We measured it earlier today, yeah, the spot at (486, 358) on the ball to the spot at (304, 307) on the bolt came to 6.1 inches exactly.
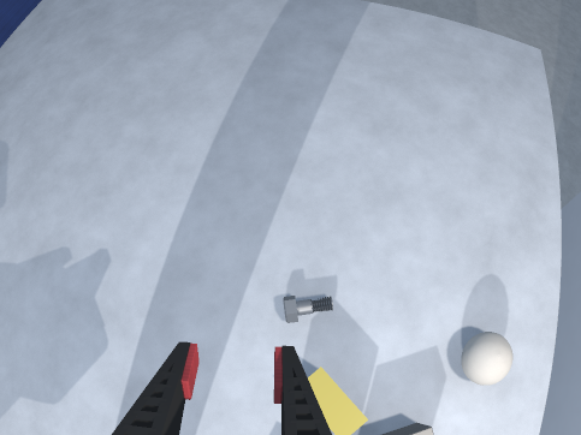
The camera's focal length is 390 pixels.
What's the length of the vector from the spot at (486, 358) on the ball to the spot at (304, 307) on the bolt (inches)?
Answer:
6.1
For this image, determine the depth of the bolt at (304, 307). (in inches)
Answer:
12.6
